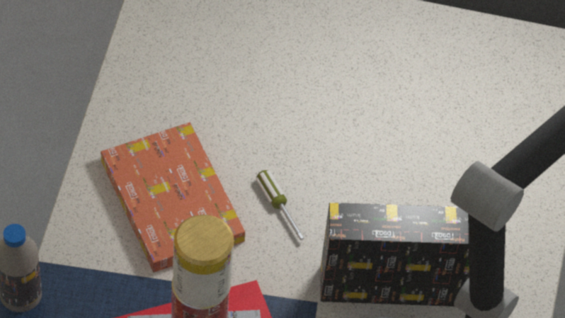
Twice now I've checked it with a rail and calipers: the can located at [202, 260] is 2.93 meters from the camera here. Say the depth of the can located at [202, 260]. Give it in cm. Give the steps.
Depth = 293.0 cm (as stated)
No estimate is needed, so the answer is 293.0 cm.
